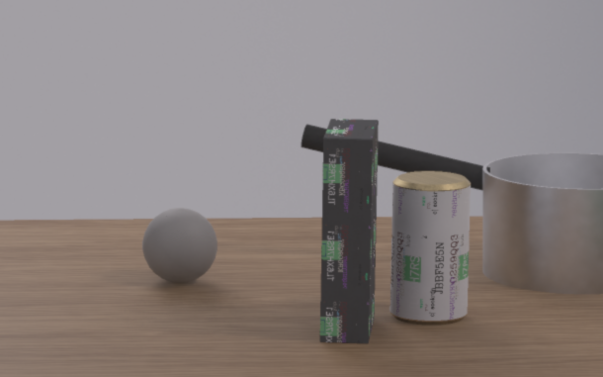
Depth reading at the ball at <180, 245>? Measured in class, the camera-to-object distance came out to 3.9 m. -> 3.9 m.
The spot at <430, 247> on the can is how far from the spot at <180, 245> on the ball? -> 0.29 m.
